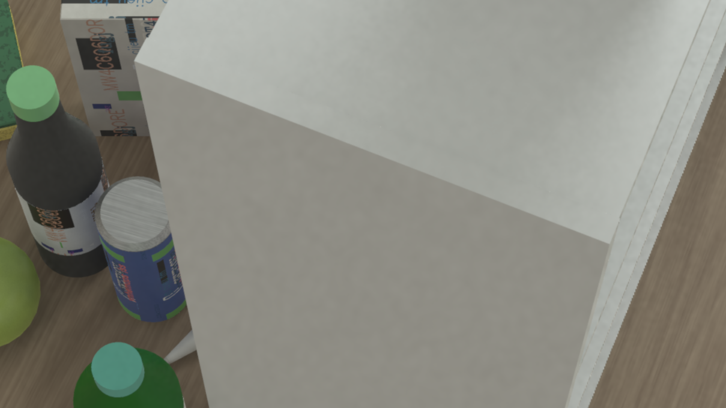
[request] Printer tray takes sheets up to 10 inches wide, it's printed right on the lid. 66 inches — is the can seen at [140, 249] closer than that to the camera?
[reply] yes
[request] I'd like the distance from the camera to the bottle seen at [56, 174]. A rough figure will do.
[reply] About 51 inches from the camera.
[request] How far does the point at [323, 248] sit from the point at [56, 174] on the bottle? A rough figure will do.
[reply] I get 15 inches.
